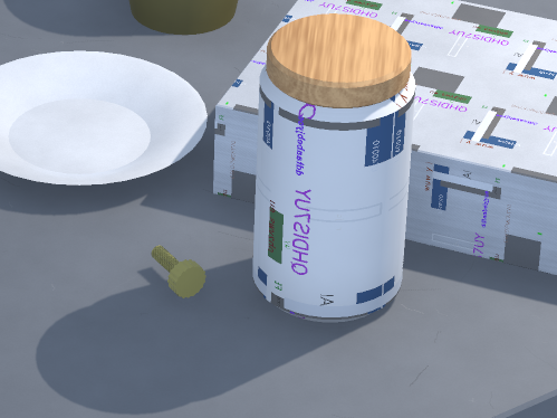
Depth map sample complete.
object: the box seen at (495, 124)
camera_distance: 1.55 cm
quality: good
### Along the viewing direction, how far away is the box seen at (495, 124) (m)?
Roughly 1.55 m. The 1.55 cm figure must have the wrong number or unit.

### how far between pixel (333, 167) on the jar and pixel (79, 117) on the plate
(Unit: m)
About 0.26 m.

